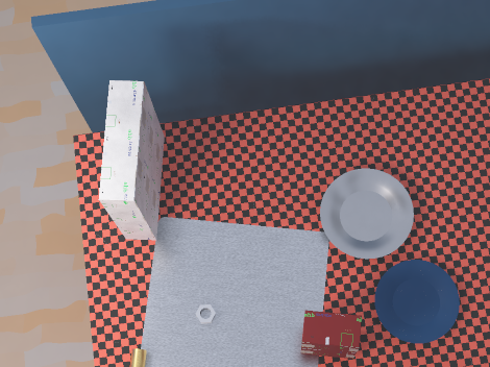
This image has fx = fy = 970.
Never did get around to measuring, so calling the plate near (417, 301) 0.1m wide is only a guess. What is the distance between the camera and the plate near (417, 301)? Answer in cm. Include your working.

Physical size ≈ 15.3 cm
Endpoints: (387, 271), (447, 331)
Size in pixels = √((447 - 387)² + (331 - 271)²) = 85 px
Depth = focal length · physical size / size in pixels = 970 · 15.3 / 85 = 174.6 cm
